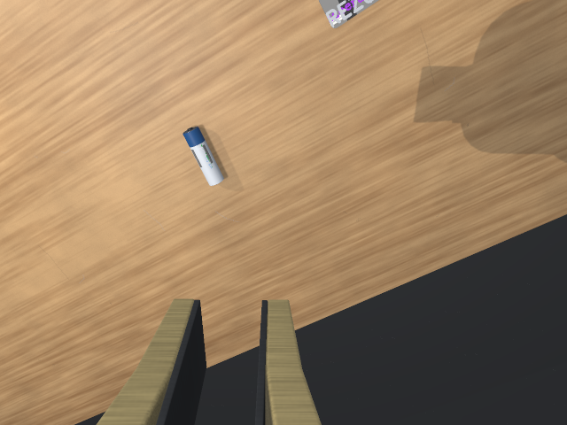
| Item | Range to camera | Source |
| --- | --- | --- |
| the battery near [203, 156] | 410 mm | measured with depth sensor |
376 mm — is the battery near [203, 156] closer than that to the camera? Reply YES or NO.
NO.

